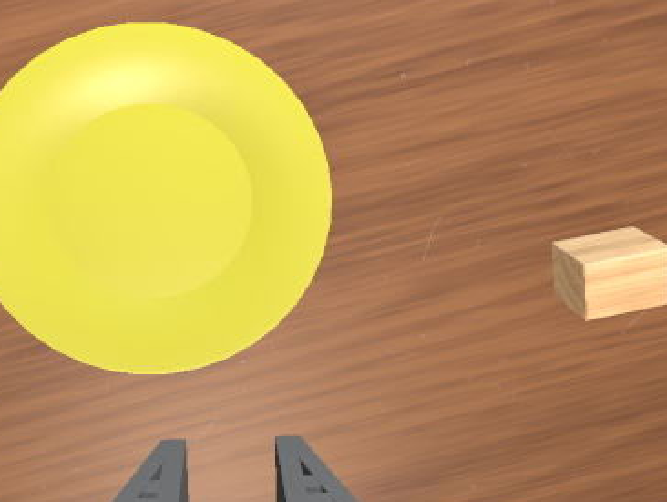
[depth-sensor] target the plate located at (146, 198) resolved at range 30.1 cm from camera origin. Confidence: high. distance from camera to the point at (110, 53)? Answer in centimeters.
About 27.2 centimeters
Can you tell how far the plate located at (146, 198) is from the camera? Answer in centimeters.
30.1 centimeters
